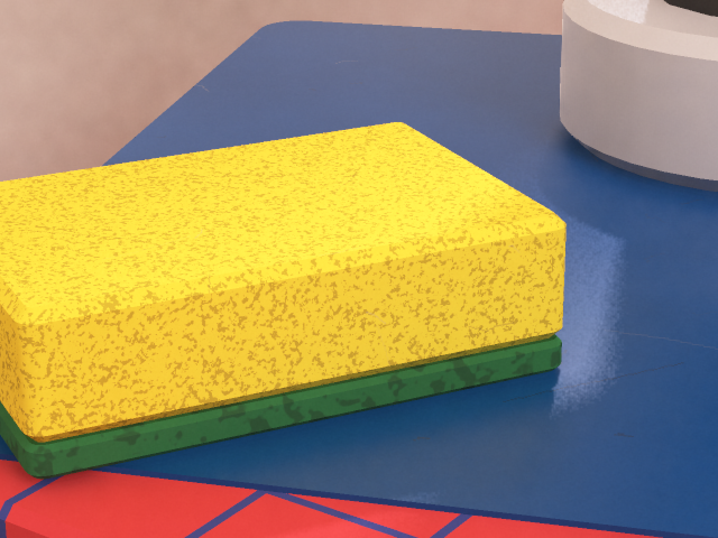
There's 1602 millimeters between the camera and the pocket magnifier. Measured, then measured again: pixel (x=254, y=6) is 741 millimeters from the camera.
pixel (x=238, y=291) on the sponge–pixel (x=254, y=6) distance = 445 millimeters.
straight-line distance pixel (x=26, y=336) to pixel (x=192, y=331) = 27 millimeters.
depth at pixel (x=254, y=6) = 741 millimeters.
